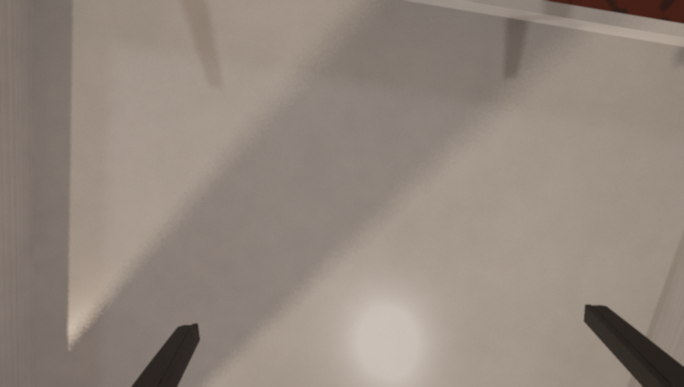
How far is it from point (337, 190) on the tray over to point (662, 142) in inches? 5.2 in
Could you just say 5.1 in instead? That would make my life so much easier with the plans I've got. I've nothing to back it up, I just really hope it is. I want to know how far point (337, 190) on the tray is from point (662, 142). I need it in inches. 5.2 in
